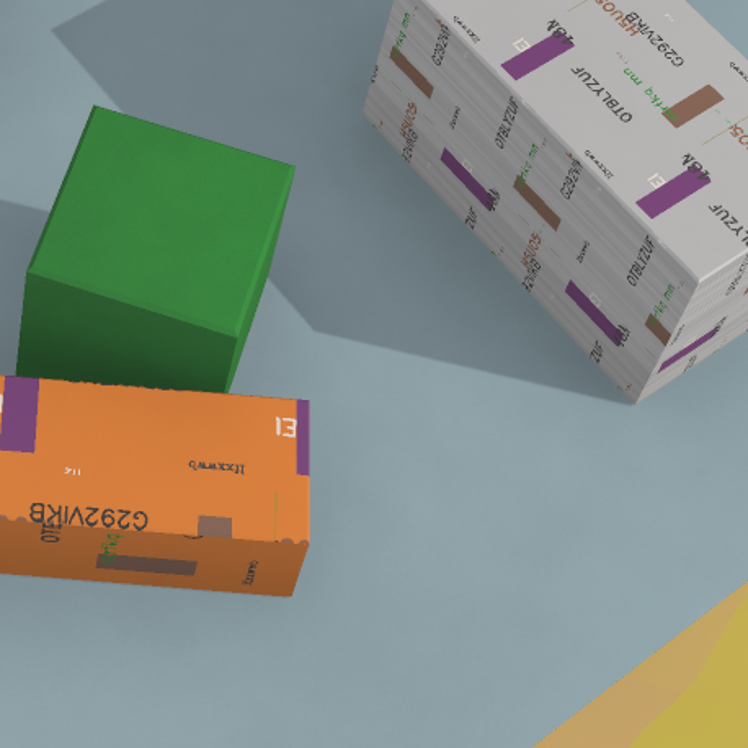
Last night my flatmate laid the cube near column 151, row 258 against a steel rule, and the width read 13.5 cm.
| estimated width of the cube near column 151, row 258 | 13.5 cm |
